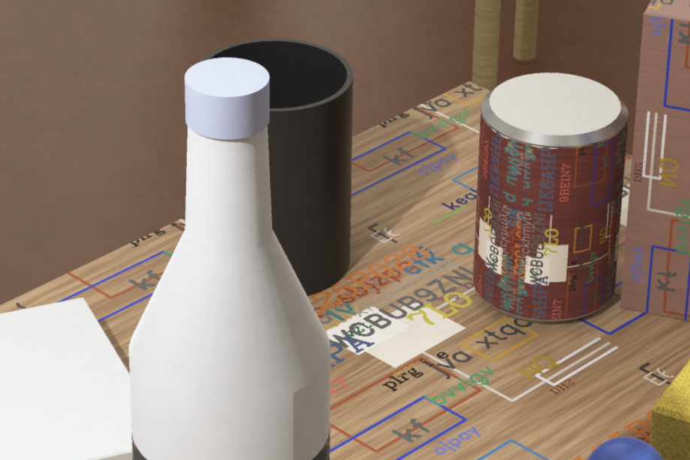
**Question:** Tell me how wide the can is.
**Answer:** about 0.073 m

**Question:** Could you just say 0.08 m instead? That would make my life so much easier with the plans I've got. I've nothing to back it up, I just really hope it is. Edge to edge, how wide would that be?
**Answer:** about 0.073 m

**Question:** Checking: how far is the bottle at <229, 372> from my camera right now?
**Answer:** about 0.99 m

